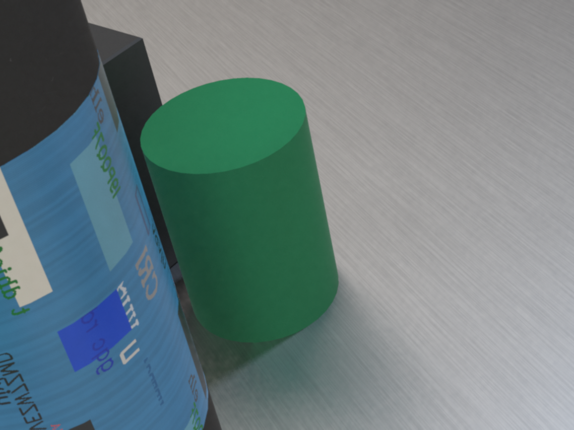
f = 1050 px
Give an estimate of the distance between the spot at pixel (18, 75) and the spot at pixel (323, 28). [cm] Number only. 35.3
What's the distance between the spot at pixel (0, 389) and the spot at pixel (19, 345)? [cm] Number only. 1.4
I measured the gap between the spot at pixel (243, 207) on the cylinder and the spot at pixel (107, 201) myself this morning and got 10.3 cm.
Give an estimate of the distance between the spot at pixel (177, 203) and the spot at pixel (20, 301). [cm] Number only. 11.7
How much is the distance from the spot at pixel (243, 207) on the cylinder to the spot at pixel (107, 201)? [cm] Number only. 10.3
